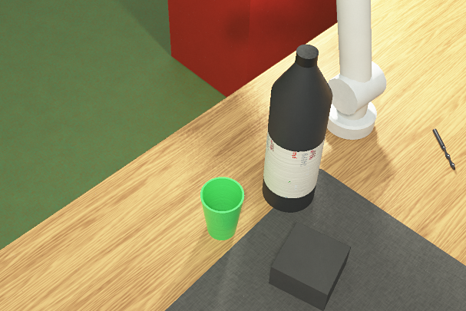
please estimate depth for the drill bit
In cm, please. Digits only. 112
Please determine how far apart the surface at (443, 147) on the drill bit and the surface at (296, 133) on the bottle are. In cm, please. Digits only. 38
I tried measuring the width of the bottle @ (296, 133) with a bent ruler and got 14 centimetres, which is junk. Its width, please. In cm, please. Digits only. 8
